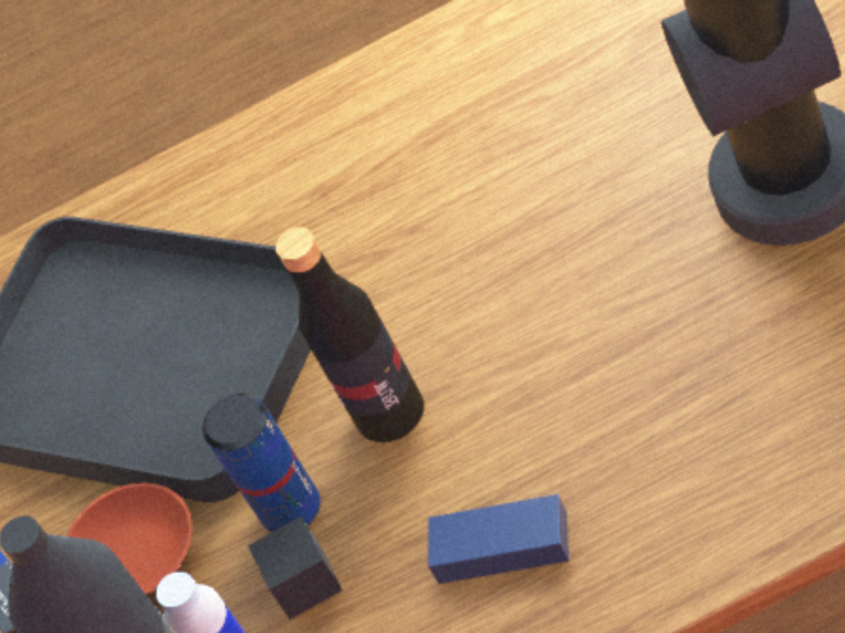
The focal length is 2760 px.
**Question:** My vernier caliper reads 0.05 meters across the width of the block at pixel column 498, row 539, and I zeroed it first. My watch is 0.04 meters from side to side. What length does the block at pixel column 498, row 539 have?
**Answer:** 0.11 meters

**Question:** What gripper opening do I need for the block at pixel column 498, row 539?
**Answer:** 0.05 meters

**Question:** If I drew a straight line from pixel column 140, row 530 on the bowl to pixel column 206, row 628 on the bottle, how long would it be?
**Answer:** 0.19 meters

